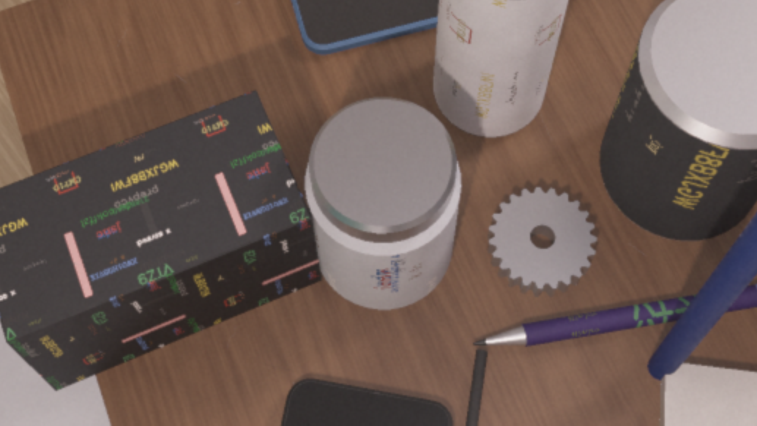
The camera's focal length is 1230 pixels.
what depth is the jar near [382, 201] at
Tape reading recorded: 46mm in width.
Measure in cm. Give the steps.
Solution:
Real span = 4.6 cm, as given
Edges: (308, 202), (457, 202)
Apparent span = 457 - 308 = 149 px
Distance from the camera = focal length * real span / apparent span = 1230 * 4.6 / 149 = 38.0 cm
